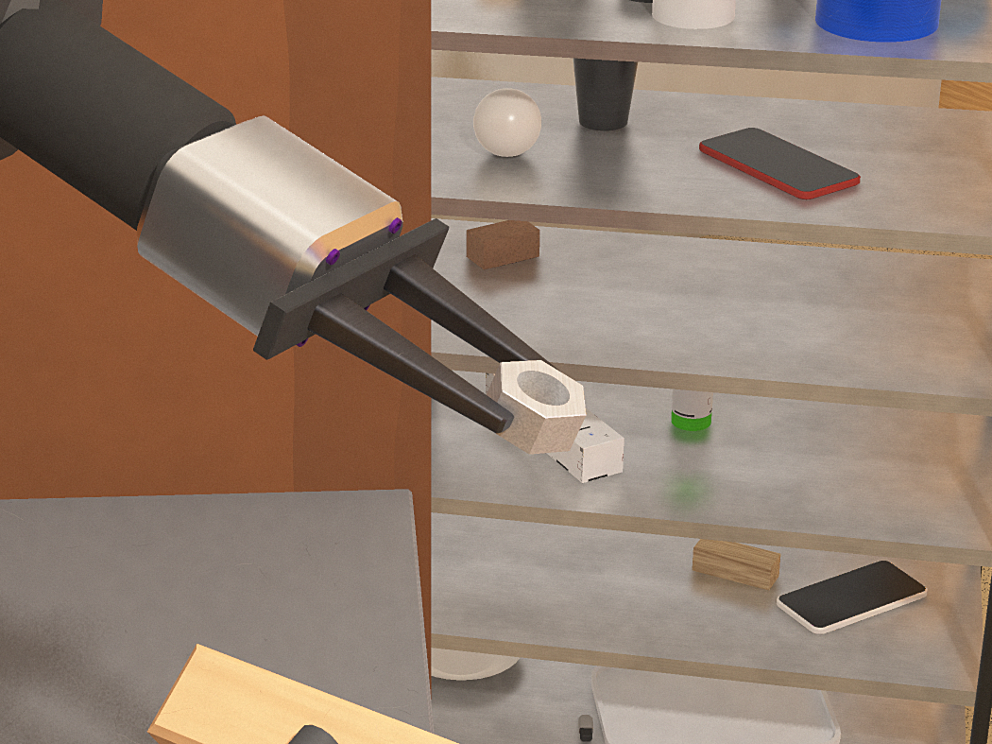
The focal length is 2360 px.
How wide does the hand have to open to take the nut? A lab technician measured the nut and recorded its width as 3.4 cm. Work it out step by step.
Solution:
Physical size ≈ 3.4 cm (as stated)
There's nothing to calculate: the width is 3.4 cm.
